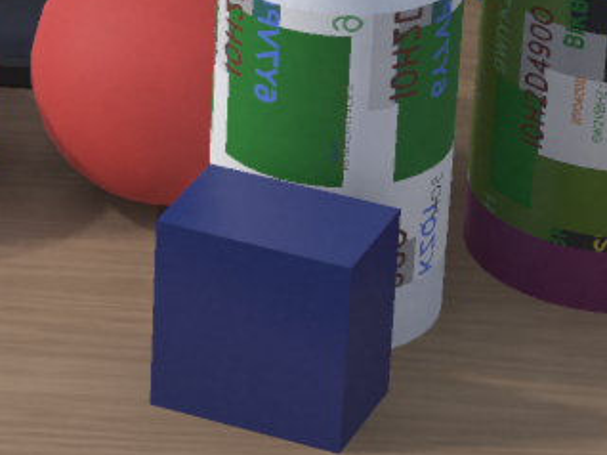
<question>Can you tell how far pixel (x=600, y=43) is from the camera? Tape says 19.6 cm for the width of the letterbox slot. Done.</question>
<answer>80.2 cm</answer>
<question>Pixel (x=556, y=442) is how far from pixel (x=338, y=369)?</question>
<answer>5 cm</answer>
